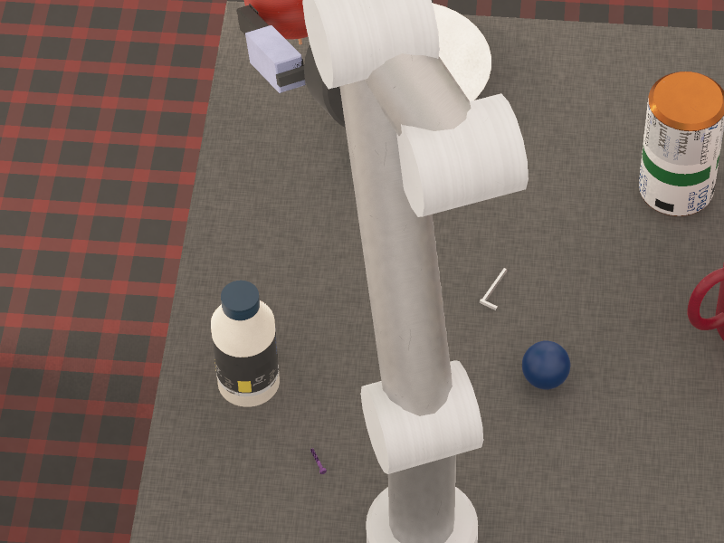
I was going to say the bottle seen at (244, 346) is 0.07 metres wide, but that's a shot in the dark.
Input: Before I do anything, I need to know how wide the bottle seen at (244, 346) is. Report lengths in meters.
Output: In reality, the bottle seen at (244, 346) is 0.05 metres wide.
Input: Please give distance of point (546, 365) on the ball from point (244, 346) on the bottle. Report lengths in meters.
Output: Taking depth into account, point (546, 365) on the ball and point (244, 346) on the bottle are 0.25 metres apart.
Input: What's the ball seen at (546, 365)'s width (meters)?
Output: The width across the ball seen at (546, 365) works out to 0.04 metres.
